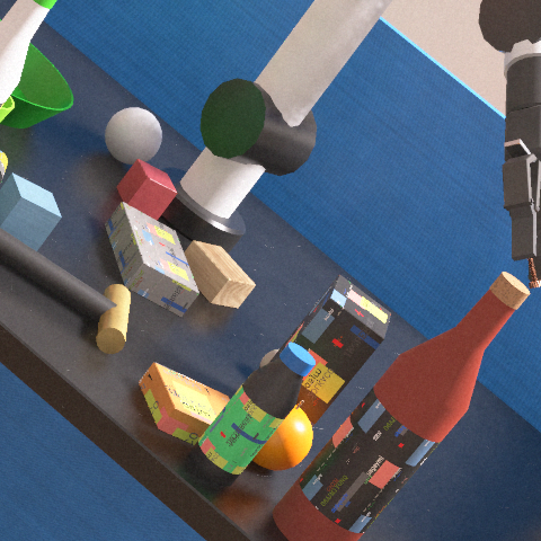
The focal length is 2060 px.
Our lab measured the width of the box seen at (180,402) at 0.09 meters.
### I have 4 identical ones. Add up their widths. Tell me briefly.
Going by the figure you gave, it's 0.36 meters.

